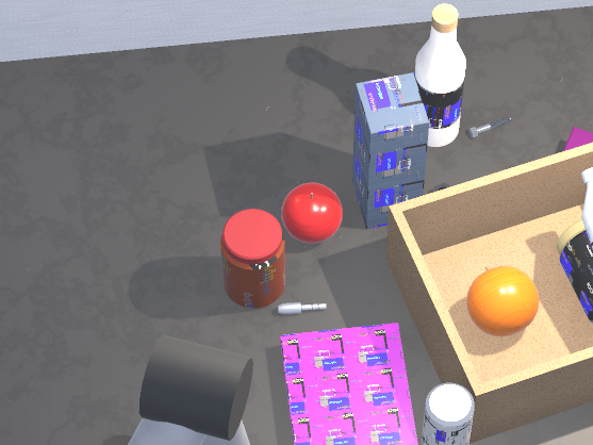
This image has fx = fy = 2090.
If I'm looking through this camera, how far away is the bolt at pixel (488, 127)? 259cm.
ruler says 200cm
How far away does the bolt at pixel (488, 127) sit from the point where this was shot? 200cm.
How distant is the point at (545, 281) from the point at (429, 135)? 18cm.
